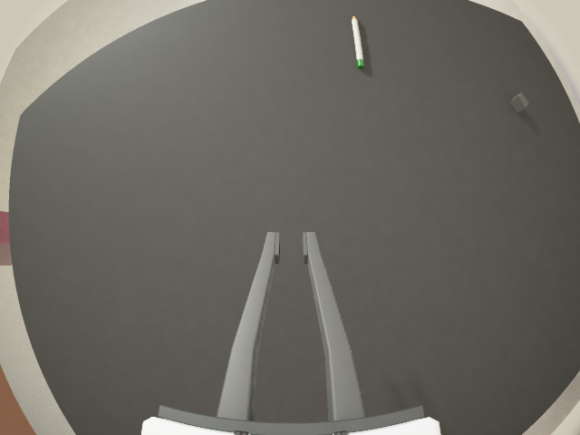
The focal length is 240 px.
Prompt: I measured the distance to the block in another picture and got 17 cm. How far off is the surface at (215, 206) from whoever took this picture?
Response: 23.7 cm

